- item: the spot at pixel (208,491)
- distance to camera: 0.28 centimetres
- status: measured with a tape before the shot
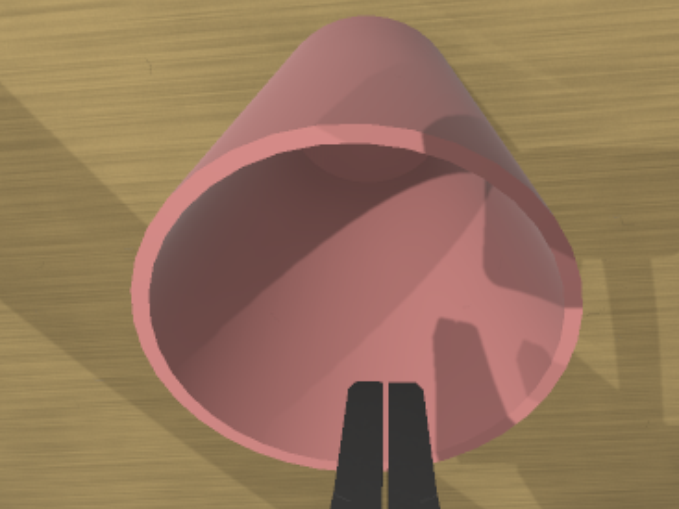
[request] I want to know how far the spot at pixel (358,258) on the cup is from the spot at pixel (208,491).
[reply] About 18.3 centimetres
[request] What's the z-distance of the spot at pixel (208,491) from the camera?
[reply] It looks closer to 31.1 centimetres, so I'd double-check that 0.28 centimetres.
